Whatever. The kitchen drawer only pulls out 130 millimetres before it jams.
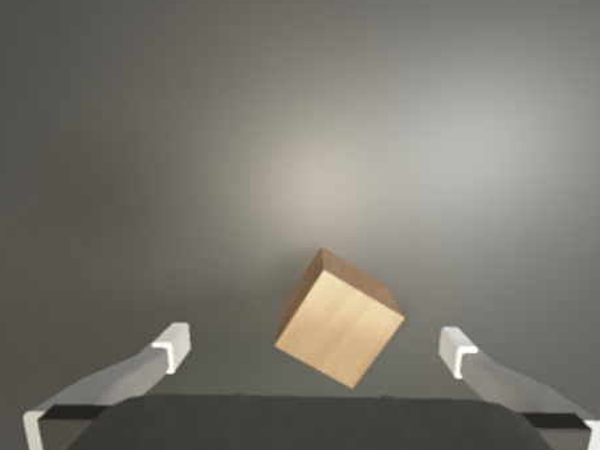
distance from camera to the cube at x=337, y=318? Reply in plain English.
The camera is 116 millimetres from the cube at x=337, y=318.
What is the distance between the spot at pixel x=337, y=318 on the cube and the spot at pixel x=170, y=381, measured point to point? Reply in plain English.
I'd say 108 millimetres.
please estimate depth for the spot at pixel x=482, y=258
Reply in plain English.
Depth: 145 millimetres.
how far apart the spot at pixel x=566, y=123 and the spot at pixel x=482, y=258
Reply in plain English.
~69 millimetres
